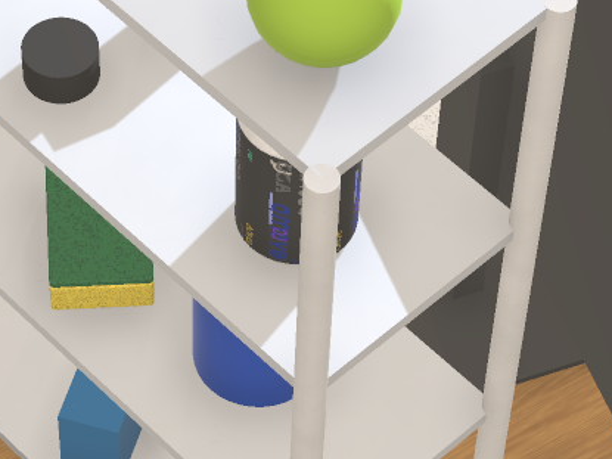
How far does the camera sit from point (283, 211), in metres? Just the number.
1.7
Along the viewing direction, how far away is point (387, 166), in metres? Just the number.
1.79
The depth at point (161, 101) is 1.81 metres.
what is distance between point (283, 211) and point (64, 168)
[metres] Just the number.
0.16
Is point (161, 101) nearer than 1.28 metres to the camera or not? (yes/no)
No
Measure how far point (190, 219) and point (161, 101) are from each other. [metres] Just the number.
0.09
